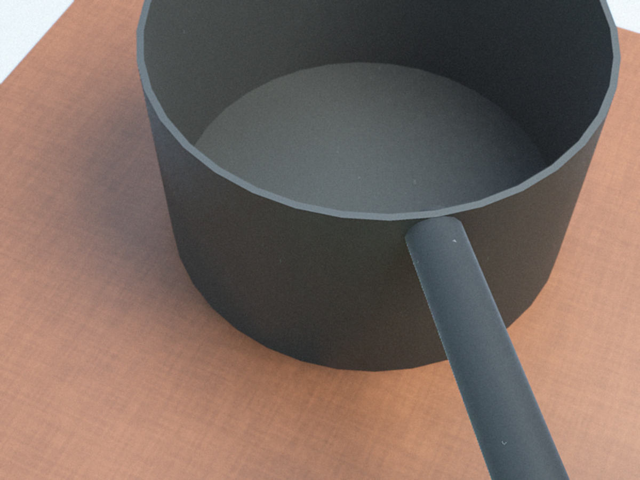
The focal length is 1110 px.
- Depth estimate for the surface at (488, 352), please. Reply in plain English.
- 356 millimetres from the camera.
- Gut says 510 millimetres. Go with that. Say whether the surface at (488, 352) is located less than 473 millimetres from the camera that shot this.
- Yes
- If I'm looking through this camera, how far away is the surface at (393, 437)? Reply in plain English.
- Depth: 478 millimetres.
